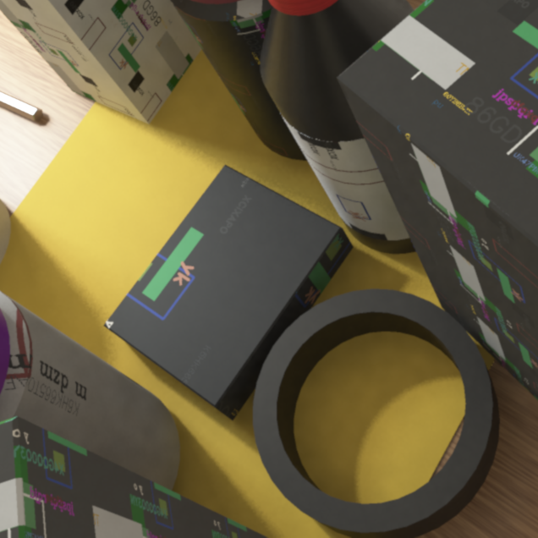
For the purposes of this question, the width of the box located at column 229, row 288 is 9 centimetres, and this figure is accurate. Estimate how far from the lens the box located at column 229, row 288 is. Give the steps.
Physical span = 9.0 cm (given)
Opposite edges: (168, 372), (294, 201)
Span in pixels = √((294 − 168)² + (372 − 201)²) = 212 px
Focal length ≈ 920 px
Depth = focal length × physical span / span in pixels = 920 × 9.0 / 212 = 39.1 cm
